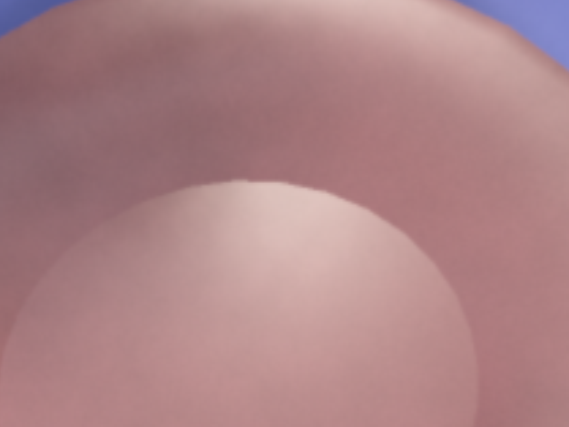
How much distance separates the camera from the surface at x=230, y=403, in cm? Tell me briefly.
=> Looks like 19.5 cm.
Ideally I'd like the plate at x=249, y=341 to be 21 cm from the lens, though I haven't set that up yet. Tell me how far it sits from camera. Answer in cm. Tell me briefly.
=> Looks like 19.1 cm.
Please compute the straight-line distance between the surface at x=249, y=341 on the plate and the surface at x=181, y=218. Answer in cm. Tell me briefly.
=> Straight line: 3.2 cm.
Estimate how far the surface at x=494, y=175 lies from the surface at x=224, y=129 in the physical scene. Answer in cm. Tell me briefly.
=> roughly 5.4 cm
